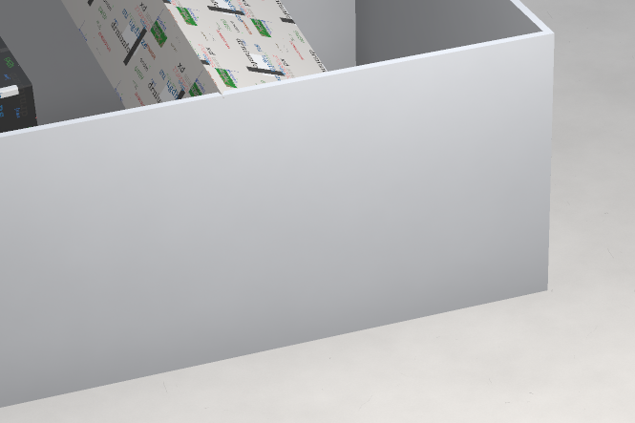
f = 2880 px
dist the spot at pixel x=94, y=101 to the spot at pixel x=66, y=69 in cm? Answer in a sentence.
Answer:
I get 3 cm.
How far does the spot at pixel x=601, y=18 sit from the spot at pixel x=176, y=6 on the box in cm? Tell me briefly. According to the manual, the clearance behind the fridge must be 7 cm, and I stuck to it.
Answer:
50 cm or so.
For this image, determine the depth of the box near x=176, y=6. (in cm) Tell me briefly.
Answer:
Depth: 163 cm.
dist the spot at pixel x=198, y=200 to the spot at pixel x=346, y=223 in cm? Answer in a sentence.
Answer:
My estimate is 9 cm.
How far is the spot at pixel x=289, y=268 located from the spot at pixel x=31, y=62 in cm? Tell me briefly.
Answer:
Somewhere around 30 cm.
